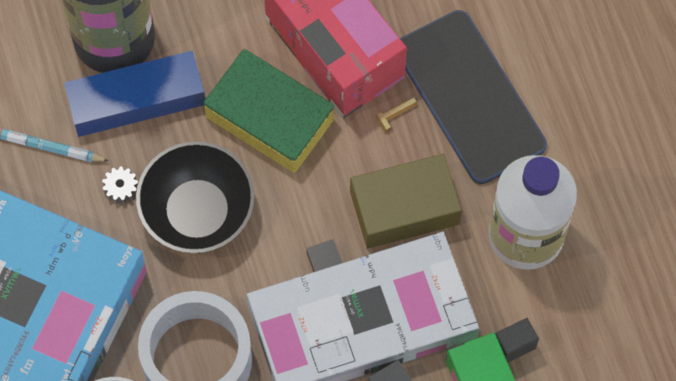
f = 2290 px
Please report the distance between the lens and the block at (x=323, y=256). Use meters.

2.01m

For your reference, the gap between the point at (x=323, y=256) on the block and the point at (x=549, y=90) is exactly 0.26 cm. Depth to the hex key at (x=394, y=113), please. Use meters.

2.06m

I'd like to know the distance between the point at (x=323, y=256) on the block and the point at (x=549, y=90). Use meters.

That 0.26 cm doesn't fit this picture. I'd estimate 0.26m.

